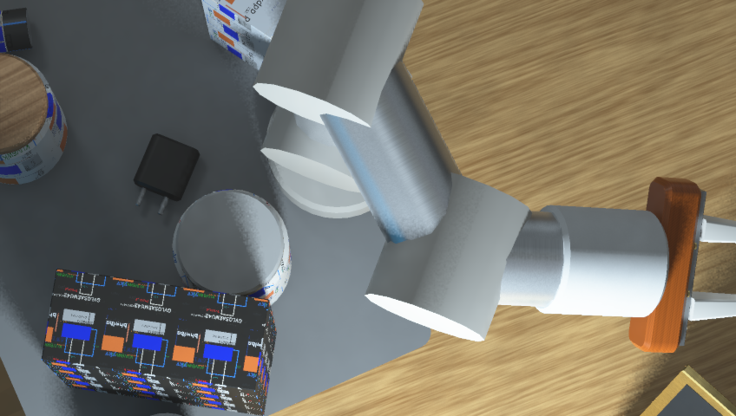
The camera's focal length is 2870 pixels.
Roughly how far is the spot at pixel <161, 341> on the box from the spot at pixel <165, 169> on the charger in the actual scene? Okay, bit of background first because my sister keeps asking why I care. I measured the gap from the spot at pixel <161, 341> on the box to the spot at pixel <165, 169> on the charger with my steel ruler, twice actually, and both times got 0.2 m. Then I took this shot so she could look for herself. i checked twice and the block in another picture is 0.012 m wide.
0.2 m
